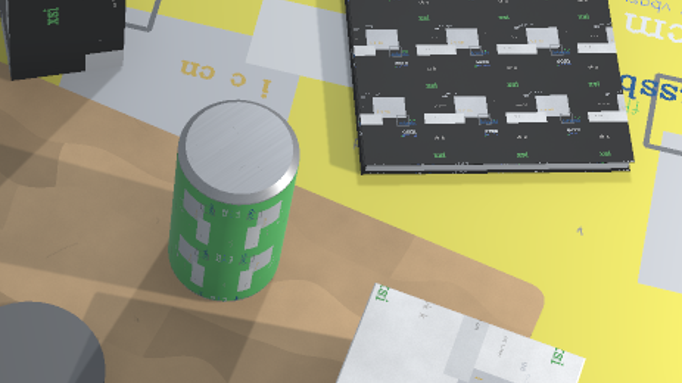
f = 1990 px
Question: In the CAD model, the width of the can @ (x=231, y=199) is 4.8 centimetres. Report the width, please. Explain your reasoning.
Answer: Physical size = 4.8 cm (as stated)
So the width is 4.8 cm.
